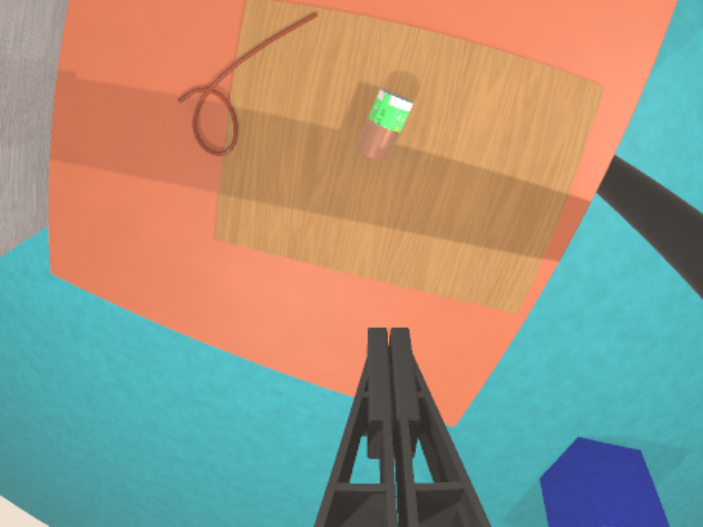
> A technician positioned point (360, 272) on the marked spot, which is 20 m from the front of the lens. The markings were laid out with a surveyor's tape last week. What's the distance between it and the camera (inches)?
Roughly 19.6 in. The 20 m figure must have the wrong number or unit.
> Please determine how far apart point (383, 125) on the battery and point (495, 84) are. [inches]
Approximately 4.6 in
